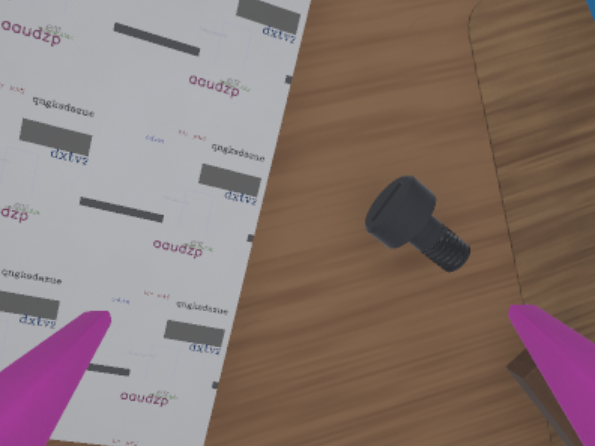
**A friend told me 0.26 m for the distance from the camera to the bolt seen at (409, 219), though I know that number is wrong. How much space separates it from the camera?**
0.186 m

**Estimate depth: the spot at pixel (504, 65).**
0.216 m

